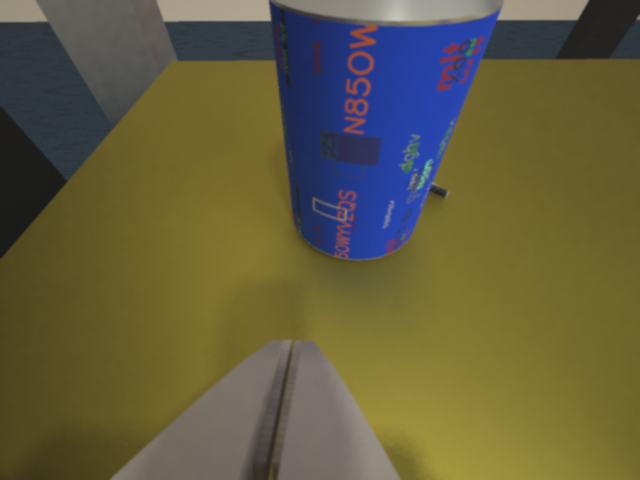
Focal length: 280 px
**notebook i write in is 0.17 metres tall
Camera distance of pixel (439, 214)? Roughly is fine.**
0.17 metres

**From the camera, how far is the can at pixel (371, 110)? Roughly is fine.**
0.09 metres

